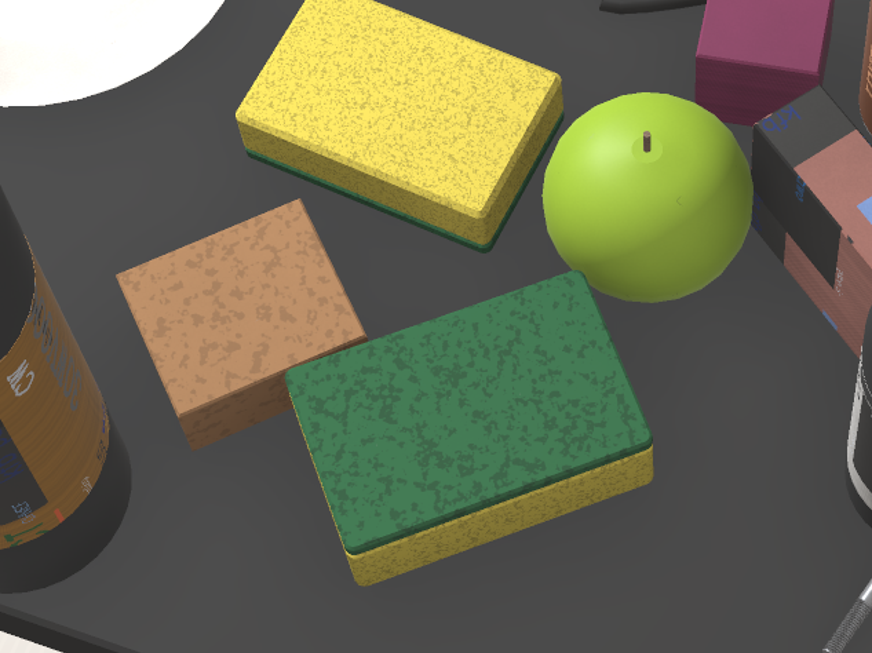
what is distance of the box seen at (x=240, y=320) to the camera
880 mm.
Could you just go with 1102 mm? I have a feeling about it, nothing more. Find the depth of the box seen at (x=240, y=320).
880 mm.
